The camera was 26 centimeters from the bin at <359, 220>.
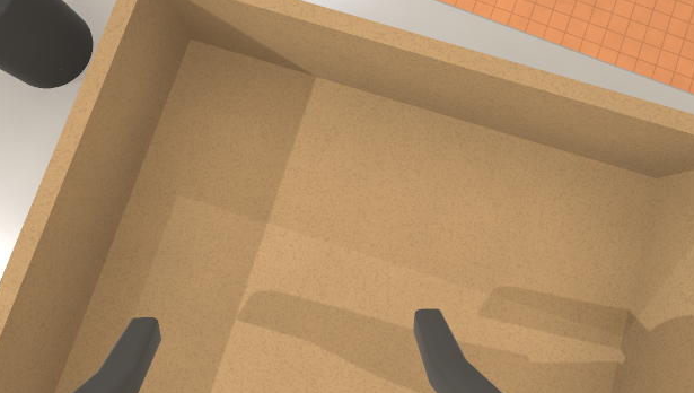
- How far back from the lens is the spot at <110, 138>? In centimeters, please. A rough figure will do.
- The depth of the spot at <110, 138> is 22 centimeters.
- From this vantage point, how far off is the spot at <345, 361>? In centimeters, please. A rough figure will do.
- Seen from the camera, the spot at <345, 361> lies at a depth of 25 centimeters.
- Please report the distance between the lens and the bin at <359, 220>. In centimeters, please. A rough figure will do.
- Relative to the camera, the bin at <359, 220> sits at a depth of 26 centimeters.
